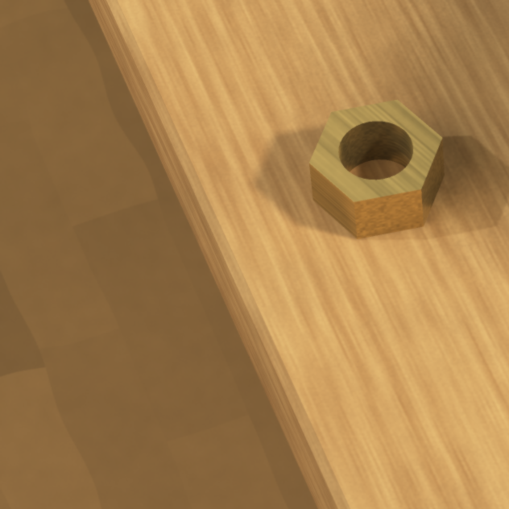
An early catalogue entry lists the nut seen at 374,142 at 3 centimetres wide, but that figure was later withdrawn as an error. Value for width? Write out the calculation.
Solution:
Depth ~ 72.2 cm
Opposite edges: (311, 181), (443, 156)
Size in pixels = sqrt((443 - 311)**2 + (181 - 156)**2) = 134 px
Focal length ~ 3310 px
Actual size = depth * size in pixels / focal length = 72.2 * 134 / 3310 = 2.9 cm
